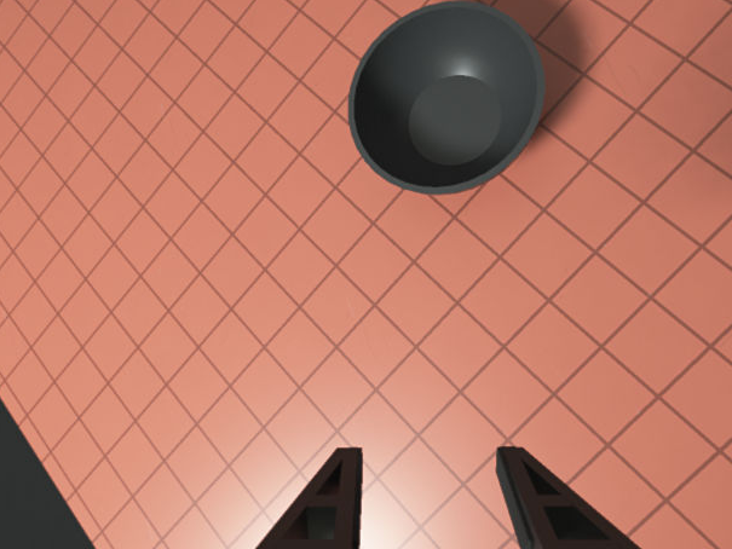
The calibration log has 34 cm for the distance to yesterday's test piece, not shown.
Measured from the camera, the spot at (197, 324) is 31.5 cm away.
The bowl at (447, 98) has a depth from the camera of 27.4 cm.
